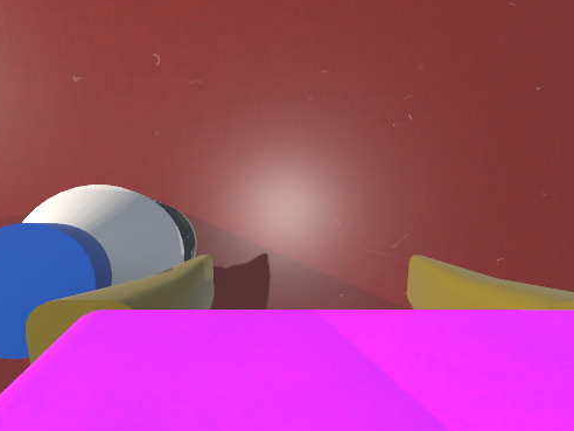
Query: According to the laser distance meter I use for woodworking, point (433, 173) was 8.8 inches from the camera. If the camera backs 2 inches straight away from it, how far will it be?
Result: 10.8 inches
